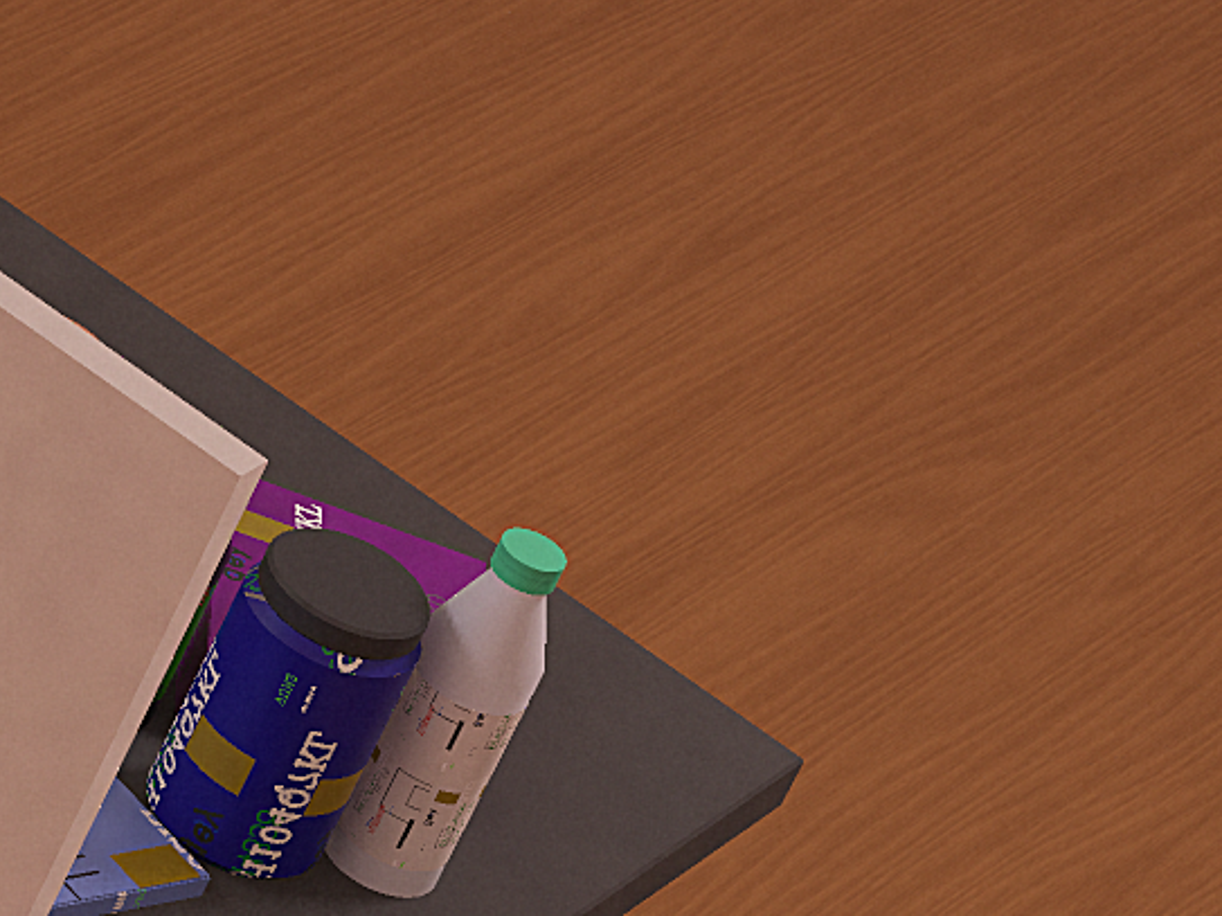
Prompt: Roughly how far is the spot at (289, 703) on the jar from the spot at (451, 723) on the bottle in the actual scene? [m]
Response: 0.08 meters

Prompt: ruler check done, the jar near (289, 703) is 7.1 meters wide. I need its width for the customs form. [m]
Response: It looks closer to 0.08 meters, so I'd double-check that 7.1 meters.

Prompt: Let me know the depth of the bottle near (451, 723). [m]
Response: 4.01 meters

